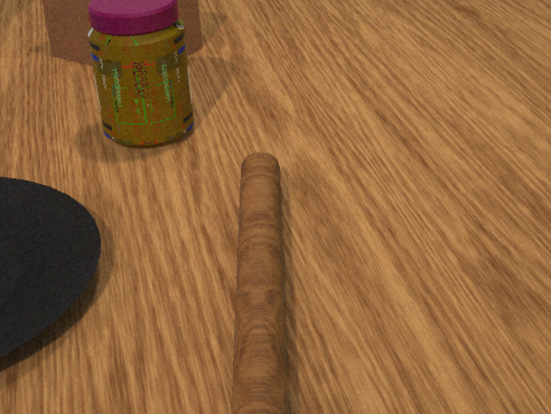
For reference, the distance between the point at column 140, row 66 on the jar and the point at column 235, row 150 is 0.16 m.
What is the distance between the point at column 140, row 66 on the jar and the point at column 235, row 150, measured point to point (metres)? Straight line: 0.16 m.
